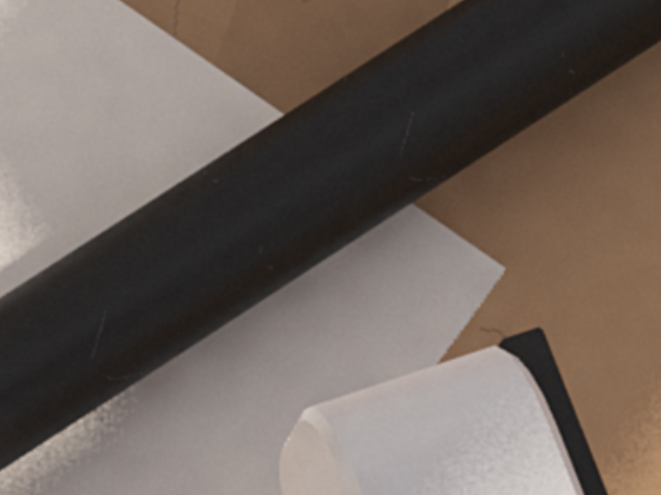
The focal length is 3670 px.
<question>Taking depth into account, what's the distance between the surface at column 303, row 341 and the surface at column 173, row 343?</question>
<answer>Roughly 2.8 centimeters.</answer>
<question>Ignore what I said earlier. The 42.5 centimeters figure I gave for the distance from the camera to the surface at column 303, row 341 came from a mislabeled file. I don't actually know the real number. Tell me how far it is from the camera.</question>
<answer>I'd say 63.1 centimeters.</answer>
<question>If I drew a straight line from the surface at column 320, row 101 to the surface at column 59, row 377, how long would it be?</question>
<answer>That's roughly 6.4 centimeters.</answer>
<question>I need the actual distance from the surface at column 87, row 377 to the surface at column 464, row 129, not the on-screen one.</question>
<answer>7.5 centimeters or so.</answer>
